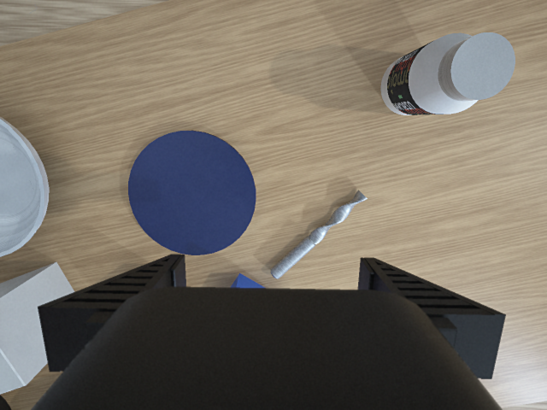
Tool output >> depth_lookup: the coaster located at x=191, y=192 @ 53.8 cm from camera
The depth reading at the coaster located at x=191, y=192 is 53.8 cm.
